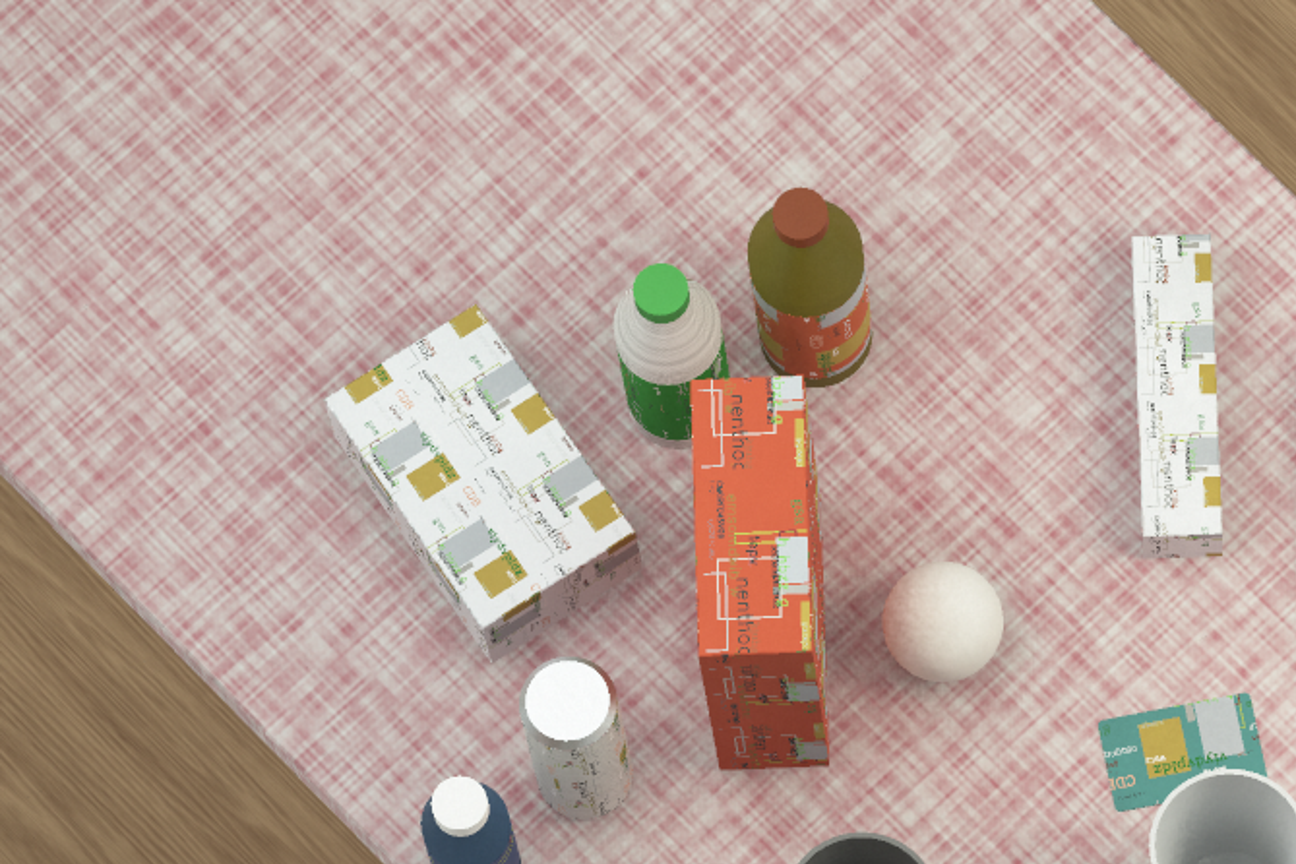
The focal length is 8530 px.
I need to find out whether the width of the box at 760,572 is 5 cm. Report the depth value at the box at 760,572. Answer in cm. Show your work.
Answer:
Actual size ≈ 6.7 cm
Opposite edges: (695, 575), (821, 570)
Size in the image = √((821 − 695)² + (575 − 570)²) = 126 px
Depth = focal length × actual size ÷ size in the image = 8530 × 6.7 ÷ 126 = 453.6 cm
